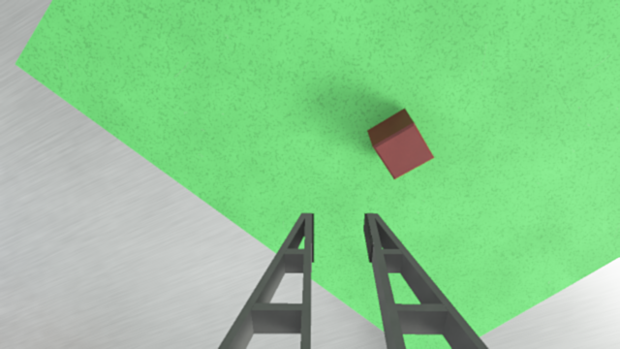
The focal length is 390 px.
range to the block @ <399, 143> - 23.6 centimetres
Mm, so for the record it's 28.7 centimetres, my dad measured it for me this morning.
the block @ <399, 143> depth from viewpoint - 28.7 centimetres
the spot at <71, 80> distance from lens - 30 centimetres
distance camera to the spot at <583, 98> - 30.6 centimetres
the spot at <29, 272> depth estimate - 39.7 centimetres
